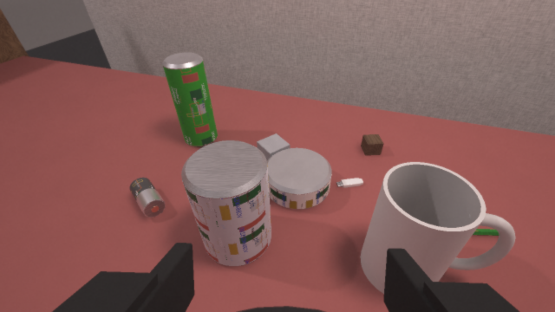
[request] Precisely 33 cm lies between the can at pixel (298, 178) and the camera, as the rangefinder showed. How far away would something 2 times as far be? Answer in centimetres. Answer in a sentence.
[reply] It works out to 66 cm.
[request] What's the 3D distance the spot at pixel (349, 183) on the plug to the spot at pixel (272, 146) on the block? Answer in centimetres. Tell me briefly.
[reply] 11.5 cm
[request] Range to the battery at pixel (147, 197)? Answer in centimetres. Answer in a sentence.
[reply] The camera is 32.4 cm from the battery at pixel (147, 197).
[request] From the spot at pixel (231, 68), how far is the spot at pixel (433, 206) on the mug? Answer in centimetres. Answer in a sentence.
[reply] It comes to 77.8 cm.
